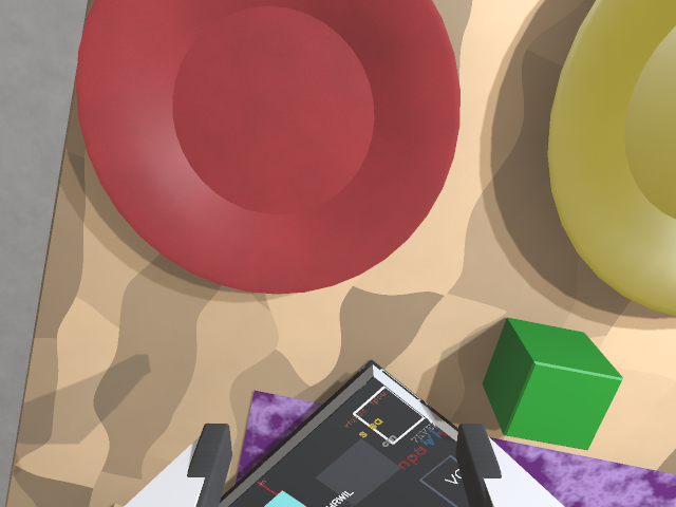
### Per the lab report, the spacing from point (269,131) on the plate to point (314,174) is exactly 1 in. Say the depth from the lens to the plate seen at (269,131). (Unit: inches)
8.2

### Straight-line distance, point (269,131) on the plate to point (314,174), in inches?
1

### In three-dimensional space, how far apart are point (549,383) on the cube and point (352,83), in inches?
5.8

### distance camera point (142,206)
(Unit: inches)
8.3

